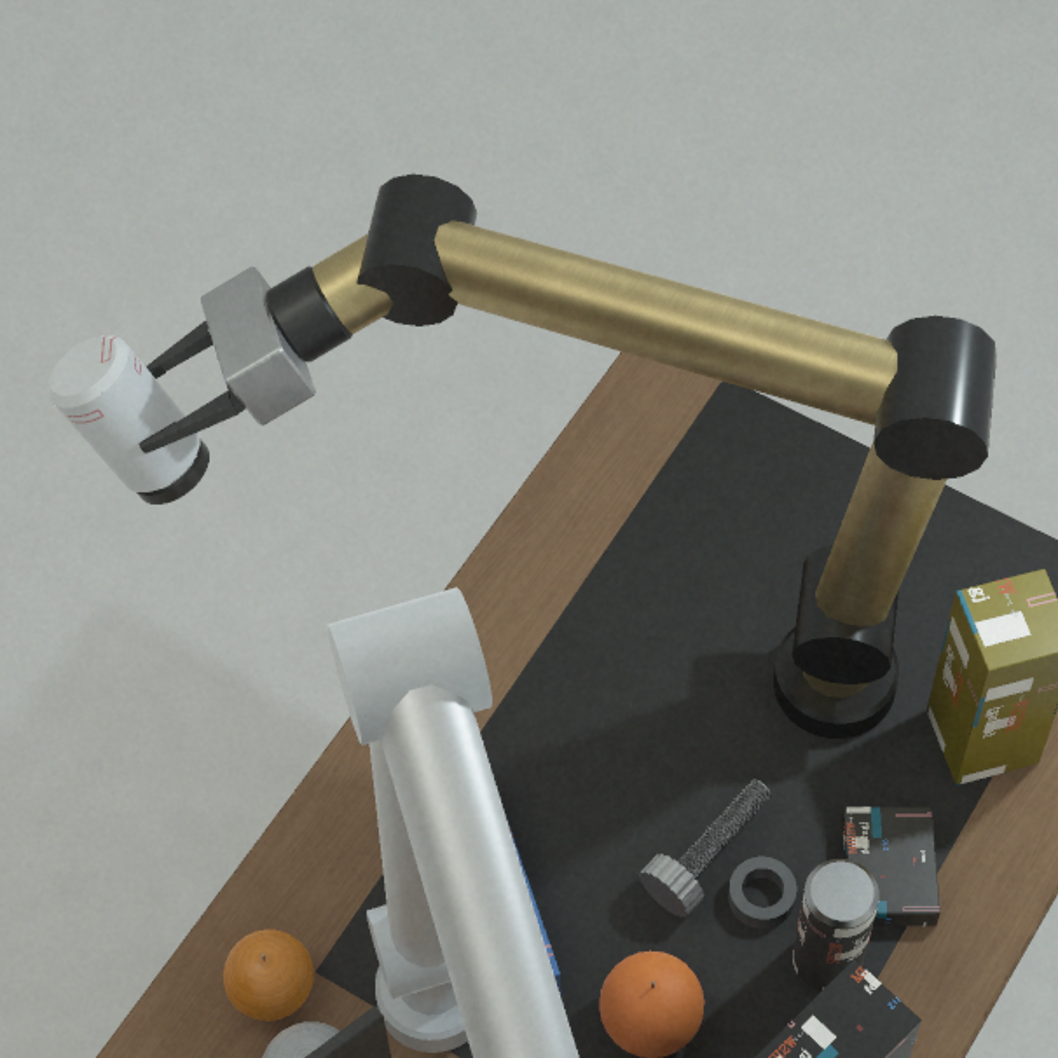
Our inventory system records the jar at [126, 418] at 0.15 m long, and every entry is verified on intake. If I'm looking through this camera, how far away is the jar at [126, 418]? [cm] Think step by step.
True size = 15.0 cm (as stated)
Edge pixels: (70, 352), (191, 490)
Size in pixels = sqrt((191 - 70)^2 + (490 - 352)^2) = 184 px
Focal length: about 2640 px
Depth = focal length * true size / size in pixels = 2640 * 15.0 / 184 = 215.2 cm
